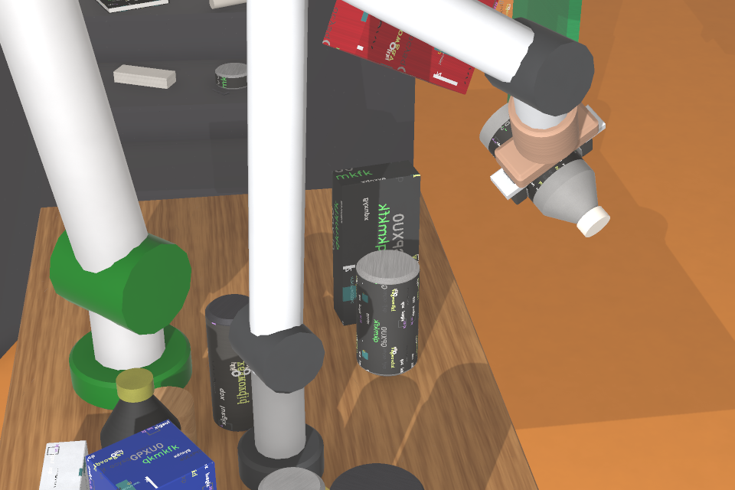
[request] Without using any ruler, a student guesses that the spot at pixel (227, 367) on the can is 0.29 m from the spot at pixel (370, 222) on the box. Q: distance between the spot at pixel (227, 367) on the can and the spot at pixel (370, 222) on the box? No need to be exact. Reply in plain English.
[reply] The direct distance between the spot at pixel (227, 367) on the can and the spot at pixel (370, 222) on the box works out to 0.25 m.
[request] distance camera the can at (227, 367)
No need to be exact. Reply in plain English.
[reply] The camera sees the can at (227, 367) at a depth of 1.2 m.
